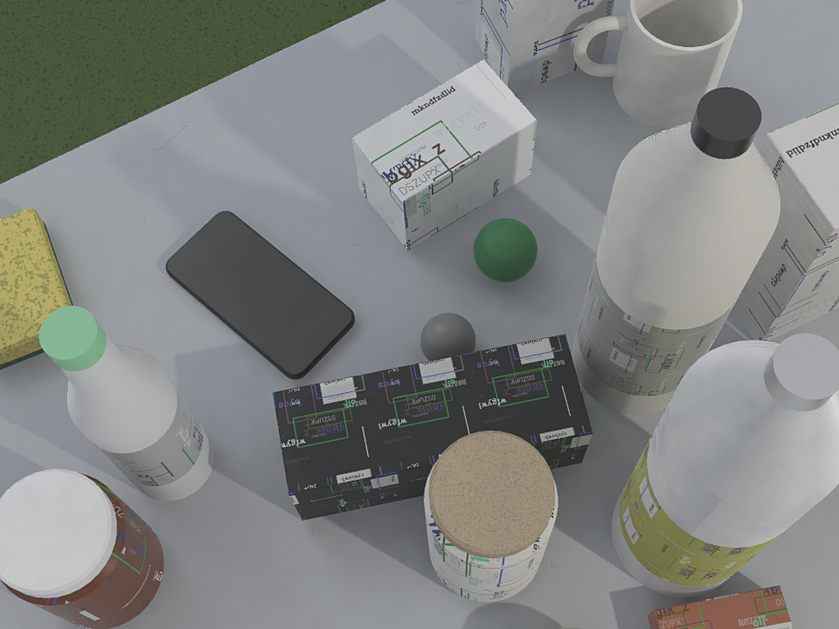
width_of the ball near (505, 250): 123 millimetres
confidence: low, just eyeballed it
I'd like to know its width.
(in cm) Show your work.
Distance from the camera ≈ 81.0 cm
Opposite edges: (474, 249), (537, 249)
Span in pixels = 537 - 474 = 63 px
Focal length ≈ 1130 px
Real span = distance from the camera · span in pixels / focal length = 81.0 · 63 / 1130 = 4.5 cm
